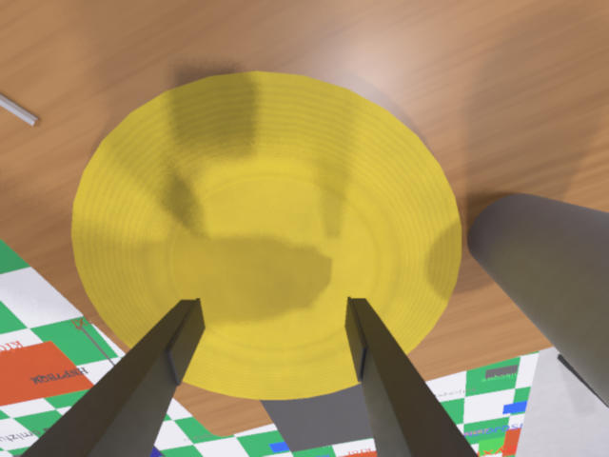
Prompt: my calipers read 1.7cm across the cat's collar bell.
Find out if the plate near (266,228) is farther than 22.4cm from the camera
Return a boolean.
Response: False

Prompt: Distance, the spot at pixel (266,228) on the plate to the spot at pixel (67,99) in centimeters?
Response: About 11cm

